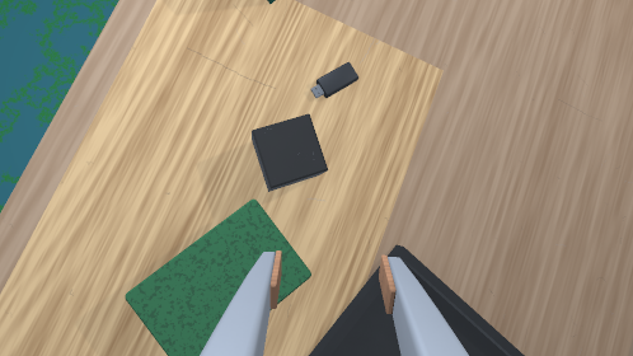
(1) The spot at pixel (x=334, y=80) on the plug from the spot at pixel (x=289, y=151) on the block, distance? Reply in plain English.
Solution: ~7 cm
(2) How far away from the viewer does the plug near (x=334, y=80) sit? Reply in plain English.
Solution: Its depth is about 27 cm.
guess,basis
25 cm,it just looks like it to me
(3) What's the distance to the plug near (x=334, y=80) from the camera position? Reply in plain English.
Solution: That's 27 cm.
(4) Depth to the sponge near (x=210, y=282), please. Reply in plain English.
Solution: Estimated at 22 cm.
